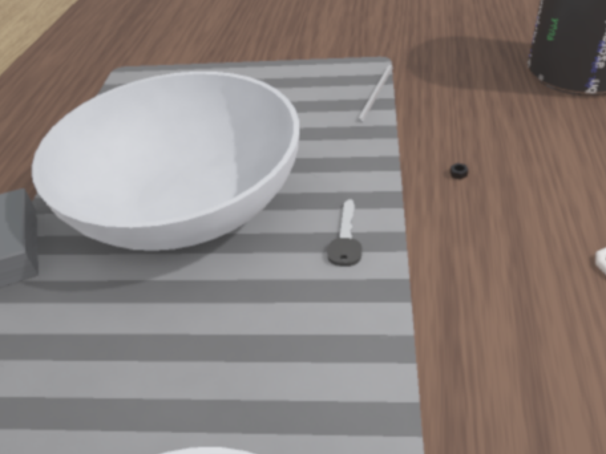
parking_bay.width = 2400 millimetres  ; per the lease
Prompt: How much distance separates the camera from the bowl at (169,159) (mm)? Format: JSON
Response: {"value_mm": 374}

